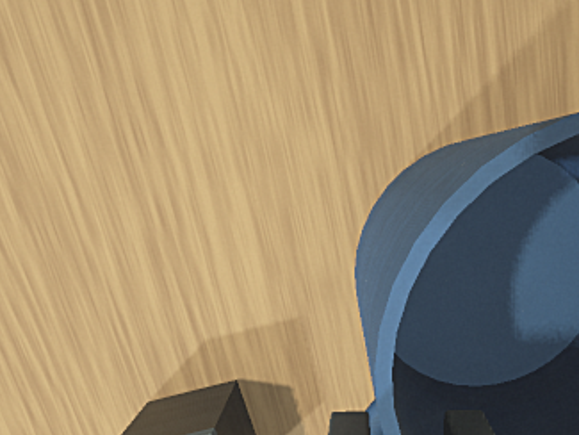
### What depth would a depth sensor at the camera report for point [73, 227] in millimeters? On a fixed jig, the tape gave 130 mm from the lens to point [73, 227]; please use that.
It's 130 mm away.

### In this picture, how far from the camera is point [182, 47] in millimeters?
The depth is 123 mm.

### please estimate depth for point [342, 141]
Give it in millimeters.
The camera is 120 mm from point [342, 141].

